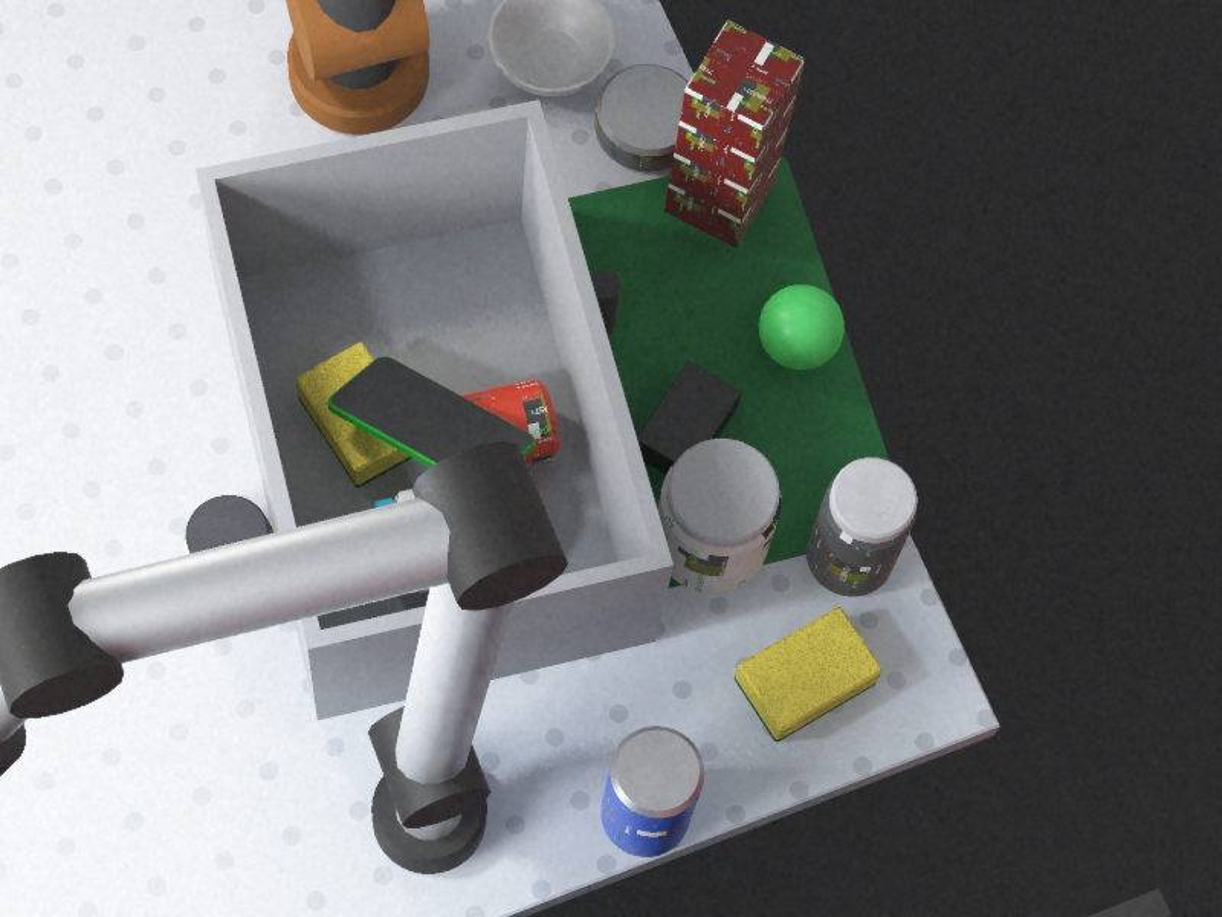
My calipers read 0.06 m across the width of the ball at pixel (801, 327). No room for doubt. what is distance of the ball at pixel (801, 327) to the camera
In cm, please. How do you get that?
True span ~ 6.0 cm, as given
Endpoints: (759, 327), (843, 327)
Span in the image = 843 - 759 = 84 px
Focal length ~ 2690 px
Distance from the camera = focal length * true span / span in the image = 2690 * 6.0 / 84 = 192.1 cm
